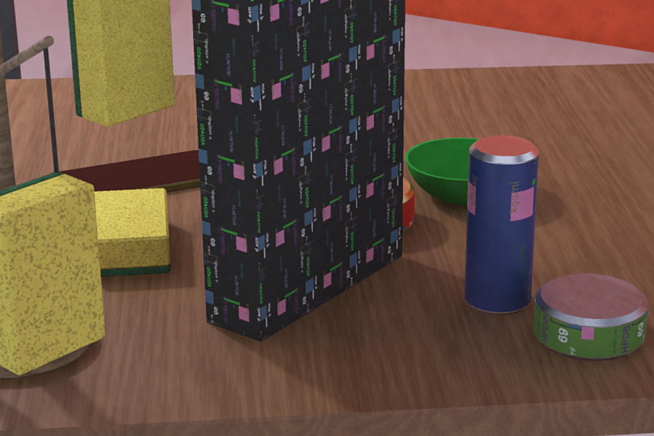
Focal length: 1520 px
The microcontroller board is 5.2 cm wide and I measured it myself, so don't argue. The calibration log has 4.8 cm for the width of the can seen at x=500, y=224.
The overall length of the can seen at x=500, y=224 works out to 12.9 cm.
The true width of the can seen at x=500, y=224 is 4.8 cm.
